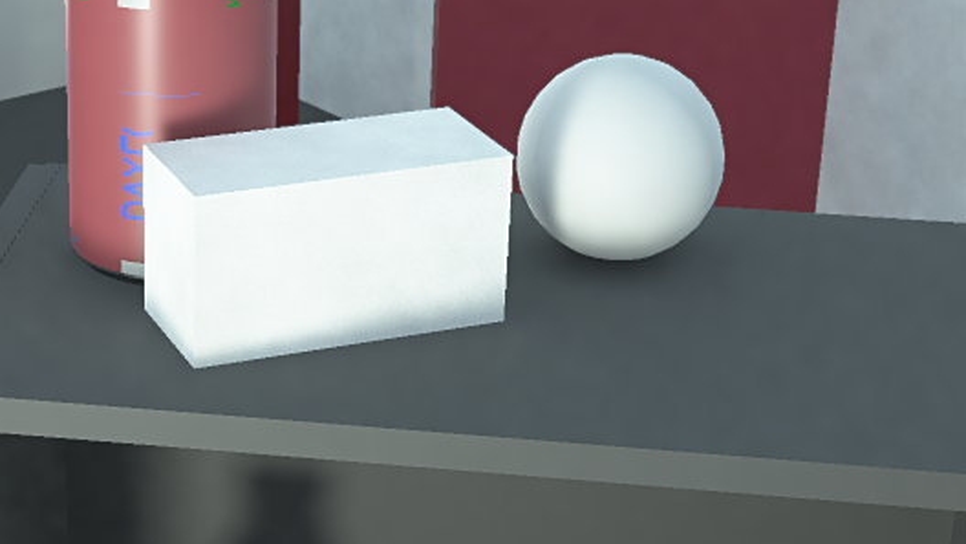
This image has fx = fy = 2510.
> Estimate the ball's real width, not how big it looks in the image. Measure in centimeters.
~6.4 cm.
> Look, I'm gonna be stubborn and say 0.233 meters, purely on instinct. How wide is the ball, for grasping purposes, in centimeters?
~6.4 cm.
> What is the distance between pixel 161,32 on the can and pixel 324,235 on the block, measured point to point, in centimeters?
~8 cm.
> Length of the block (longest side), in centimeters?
~11.1 cm.
